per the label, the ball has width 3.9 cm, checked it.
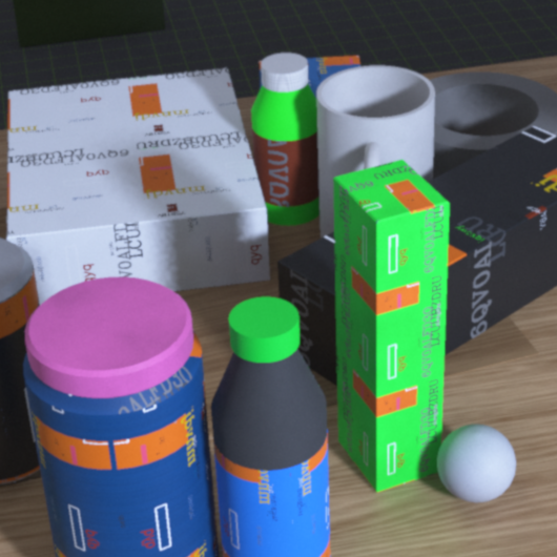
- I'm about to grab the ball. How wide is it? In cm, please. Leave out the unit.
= 3.9
